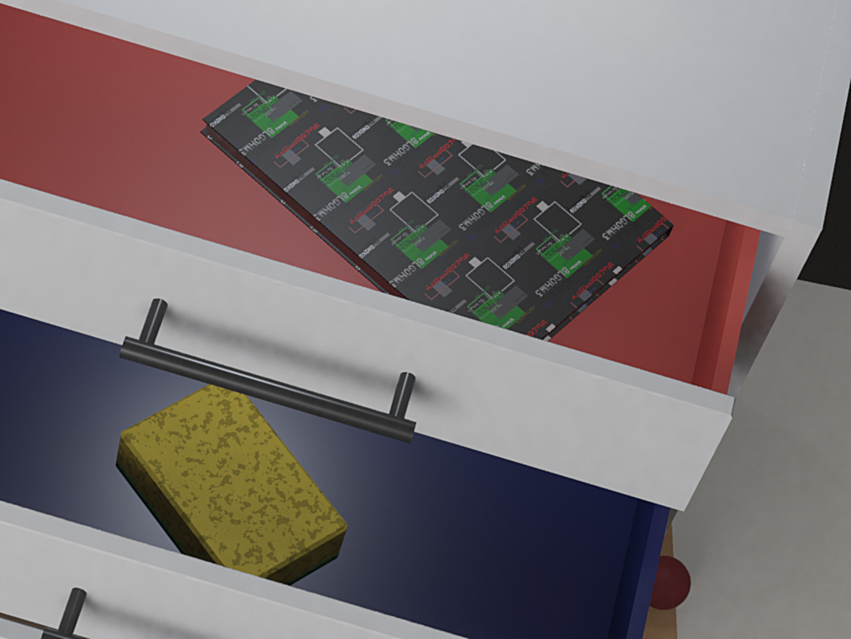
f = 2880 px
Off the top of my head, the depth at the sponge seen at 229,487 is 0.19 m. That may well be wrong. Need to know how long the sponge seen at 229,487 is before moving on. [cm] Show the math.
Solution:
Distance from the camera ~ 150.4 cm
Edge pixels: (163, 409), (296, 581)
Size in pixels = sqrt((296 - 163)**2 + (581 - 409)**2) = 217 px
Physical size = distance from the camera * size in pixels / focal length = 150.4 * 217 / 2880 = 11.3 cm
